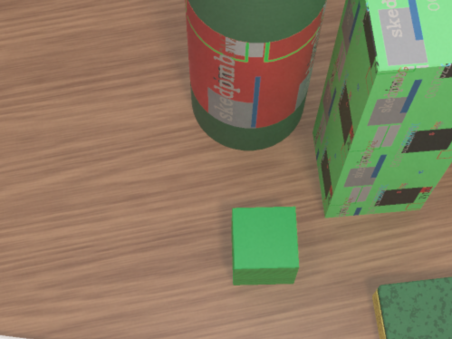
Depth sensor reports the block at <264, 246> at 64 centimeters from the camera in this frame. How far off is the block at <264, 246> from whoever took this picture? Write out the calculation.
Distance ≈ 64.0 cm (your figure)
So the depth is 64.0 cm.
